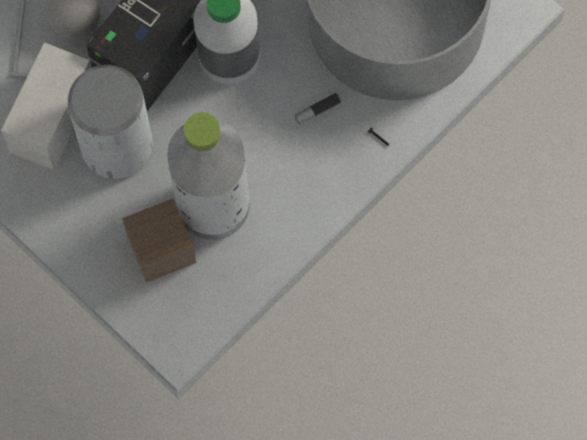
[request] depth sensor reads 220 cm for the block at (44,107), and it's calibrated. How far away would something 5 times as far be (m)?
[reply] 11 m
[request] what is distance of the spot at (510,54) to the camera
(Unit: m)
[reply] 2.27 m
